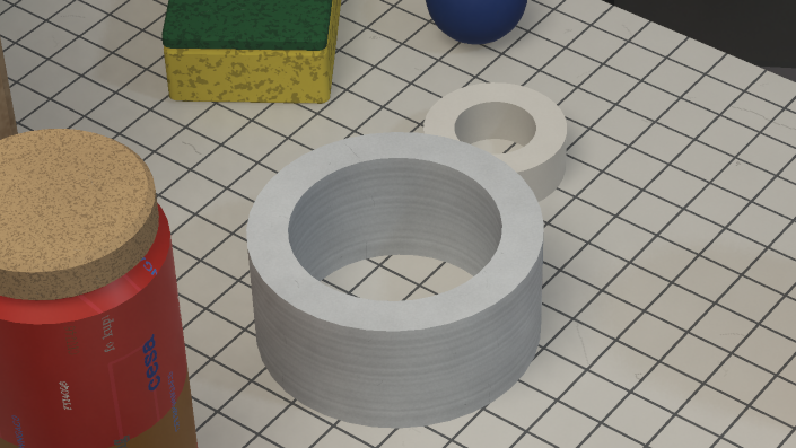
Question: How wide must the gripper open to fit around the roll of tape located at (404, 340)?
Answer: 4 inches, roughly.

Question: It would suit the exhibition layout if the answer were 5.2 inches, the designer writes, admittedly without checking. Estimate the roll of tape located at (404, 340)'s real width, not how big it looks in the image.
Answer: My estimate is 4 inches.

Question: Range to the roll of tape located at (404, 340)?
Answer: The depth is 31.3 inches.

